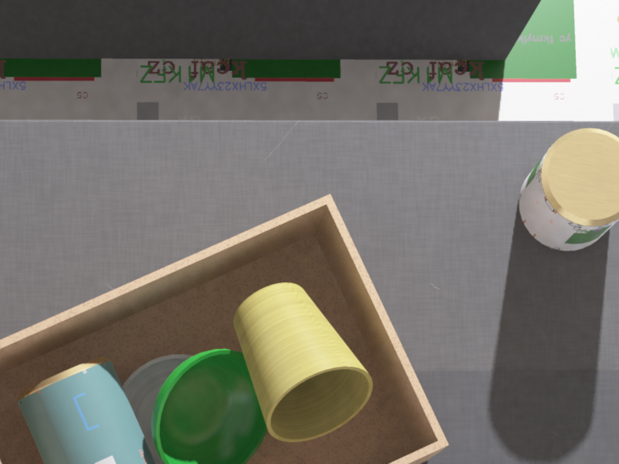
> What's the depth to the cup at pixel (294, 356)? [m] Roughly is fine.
About 1.6 metres
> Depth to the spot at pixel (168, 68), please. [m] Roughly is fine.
About 2.5 metres
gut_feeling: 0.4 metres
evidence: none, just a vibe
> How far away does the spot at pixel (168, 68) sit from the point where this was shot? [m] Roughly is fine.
About 2.5 metres
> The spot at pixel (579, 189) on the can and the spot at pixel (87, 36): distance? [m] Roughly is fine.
About 0.8 metres
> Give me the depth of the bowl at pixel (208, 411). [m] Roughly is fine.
About 1.7 metres
